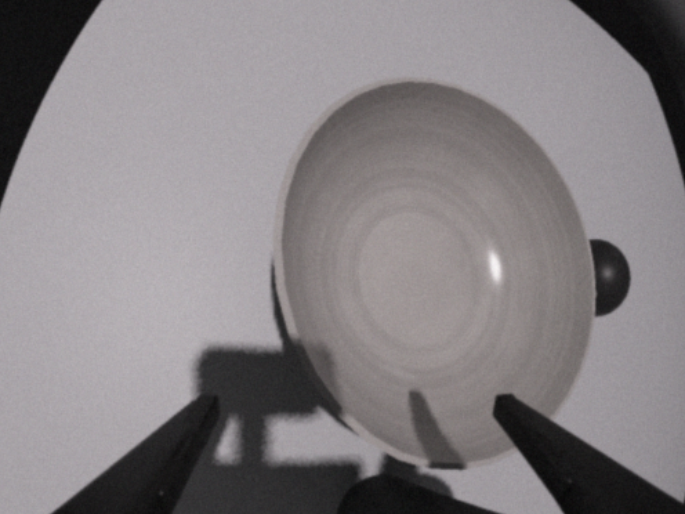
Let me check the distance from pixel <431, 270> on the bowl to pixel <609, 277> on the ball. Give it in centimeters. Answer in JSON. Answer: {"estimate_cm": 12.6}
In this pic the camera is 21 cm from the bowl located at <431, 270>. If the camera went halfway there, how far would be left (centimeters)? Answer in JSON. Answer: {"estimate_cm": 10.5}
